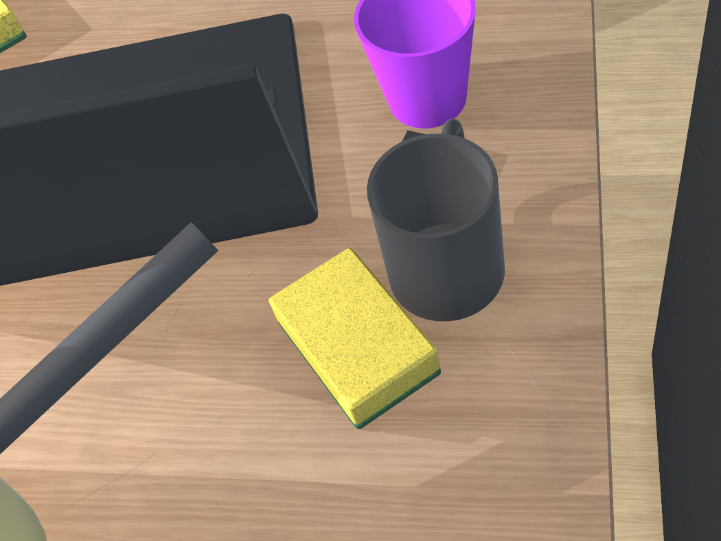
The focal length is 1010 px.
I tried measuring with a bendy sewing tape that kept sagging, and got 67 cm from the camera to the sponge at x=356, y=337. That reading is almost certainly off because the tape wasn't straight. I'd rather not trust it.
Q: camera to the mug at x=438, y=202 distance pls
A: 65.9 cm.
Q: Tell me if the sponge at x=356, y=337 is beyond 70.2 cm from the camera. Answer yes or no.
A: No.
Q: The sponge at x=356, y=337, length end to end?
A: 10.1 cm.
